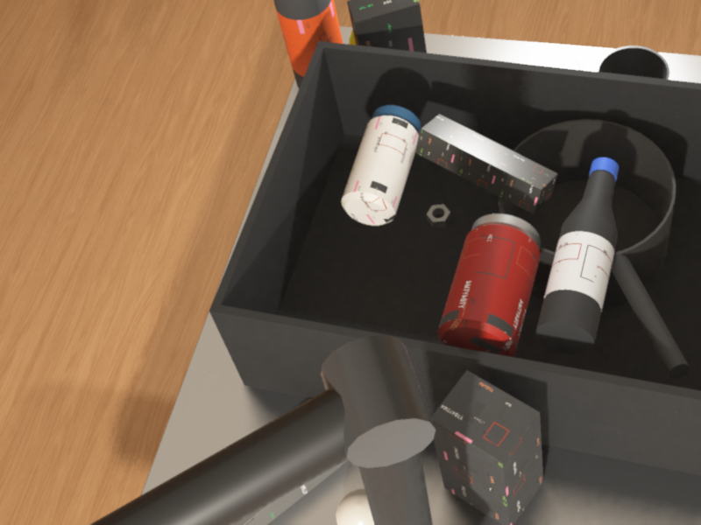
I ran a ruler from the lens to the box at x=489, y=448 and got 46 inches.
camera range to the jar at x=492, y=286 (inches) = 49.6
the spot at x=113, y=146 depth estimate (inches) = 103.4
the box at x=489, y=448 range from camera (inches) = 46
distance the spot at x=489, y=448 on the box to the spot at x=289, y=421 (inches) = 16.1
